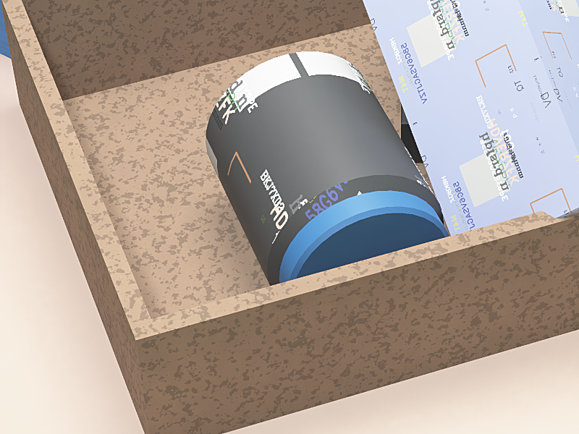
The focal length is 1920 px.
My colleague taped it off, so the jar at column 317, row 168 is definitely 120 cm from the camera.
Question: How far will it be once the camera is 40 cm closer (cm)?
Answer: 80 cm.

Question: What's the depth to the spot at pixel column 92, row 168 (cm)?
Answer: 138.6 cm.

